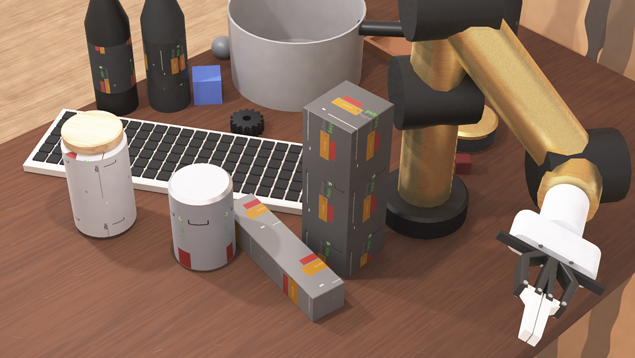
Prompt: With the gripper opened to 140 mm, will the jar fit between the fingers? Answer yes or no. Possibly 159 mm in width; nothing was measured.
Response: Yes.

